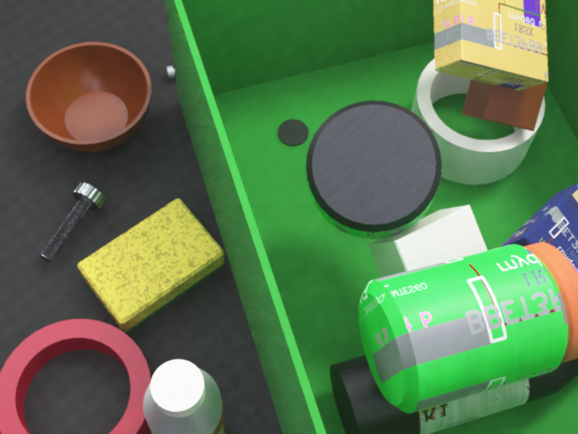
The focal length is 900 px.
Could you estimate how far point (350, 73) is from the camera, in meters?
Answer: 0.746 m
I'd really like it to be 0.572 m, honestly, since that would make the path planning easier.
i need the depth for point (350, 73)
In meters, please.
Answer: 0.746 m
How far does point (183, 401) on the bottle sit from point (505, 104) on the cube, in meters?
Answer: 0.313 m
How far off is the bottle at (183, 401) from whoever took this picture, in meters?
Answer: 0.499 m
